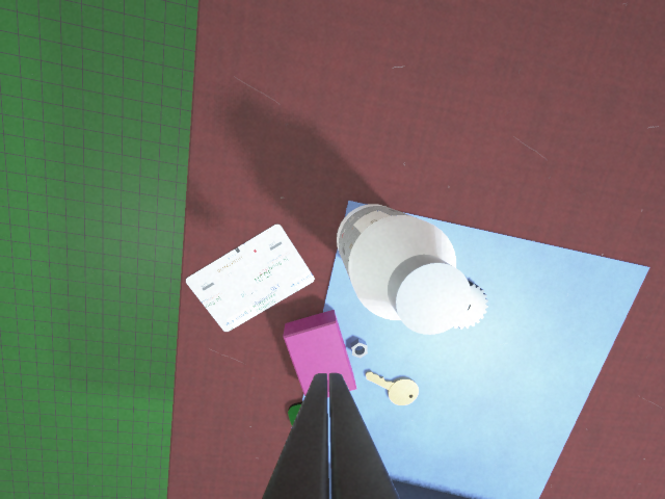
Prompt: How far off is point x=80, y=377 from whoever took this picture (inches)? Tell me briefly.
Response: The distance between the lens and point x=80, y=377 is 41.4 inches.

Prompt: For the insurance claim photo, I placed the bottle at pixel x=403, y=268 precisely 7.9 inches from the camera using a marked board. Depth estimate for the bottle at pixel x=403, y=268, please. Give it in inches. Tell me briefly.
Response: The bottle at pixel x=403, y=268 has a depth from the camera of 7.9 inches.

